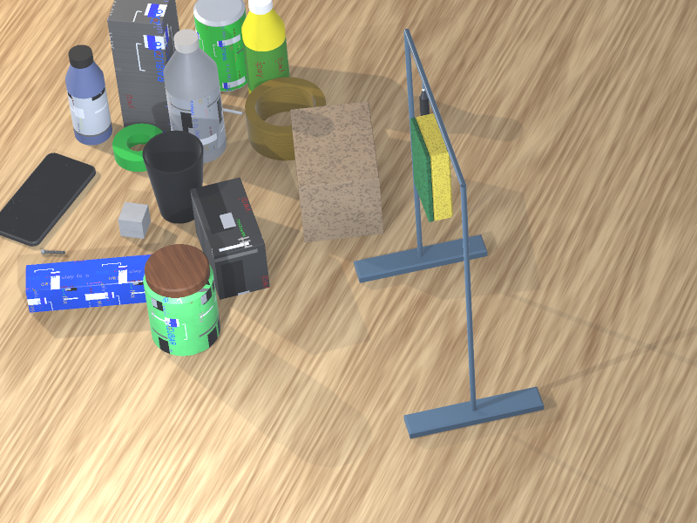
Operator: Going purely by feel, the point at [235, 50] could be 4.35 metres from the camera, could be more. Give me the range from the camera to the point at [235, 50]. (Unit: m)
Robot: 3.94 metres
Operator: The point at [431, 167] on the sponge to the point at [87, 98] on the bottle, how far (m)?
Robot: 0.66 metres
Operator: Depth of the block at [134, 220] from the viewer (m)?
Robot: 3.8 metres
